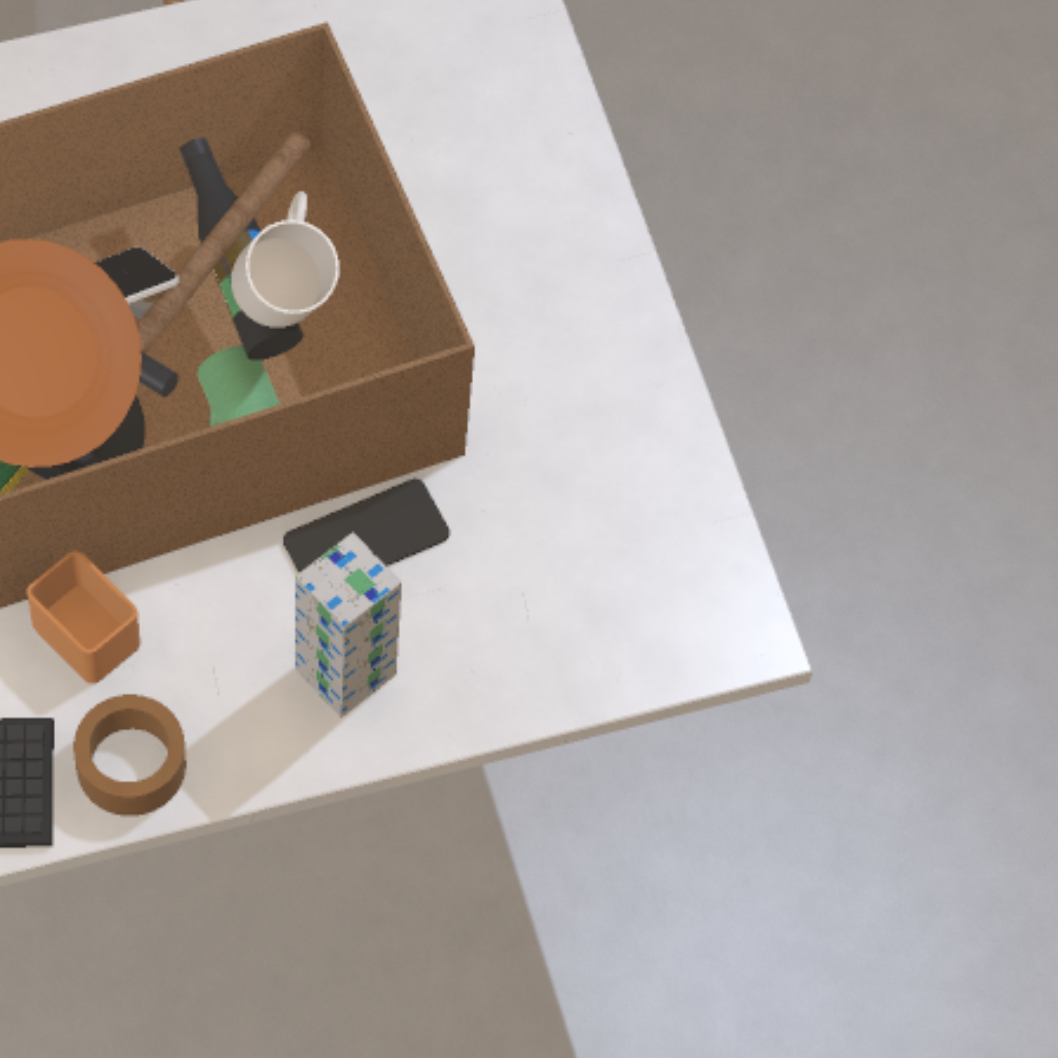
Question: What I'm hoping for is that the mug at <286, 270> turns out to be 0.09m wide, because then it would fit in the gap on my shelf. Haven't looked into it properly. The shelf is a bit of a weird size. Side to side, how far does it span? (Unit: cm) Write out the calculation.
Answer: Depth ≈ 343.6 cm
Edges: (246, 314), (323, 234)
Size in the image = √((323 − 246)² + (314 − 234)²) = 111 px
Focal length ≈ 3550 px
Actual size = depth × size in the image ÷ focal length = 343.6 × 111 ÷ 3550 = 10.7 cm
